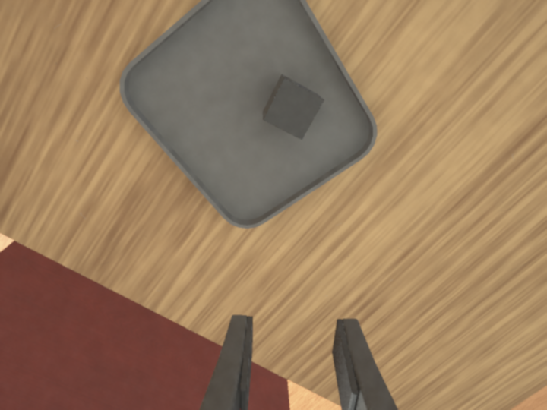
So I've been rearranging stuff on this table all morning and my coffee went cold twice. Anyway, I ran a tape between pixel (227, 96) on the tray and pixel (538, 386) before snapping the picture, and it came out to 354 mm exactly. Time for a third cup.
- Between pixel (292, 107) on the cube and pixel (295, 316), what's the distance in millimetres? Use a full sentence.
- Between pixel (292, 107) on the cube and pixel (295, 316), the distance is 159 mm.
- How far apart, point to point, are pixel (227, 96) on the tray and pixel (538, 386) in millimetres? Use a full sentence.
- From pixel (227, 96) on the tray to pixel (538, 386) it is 354 mm.
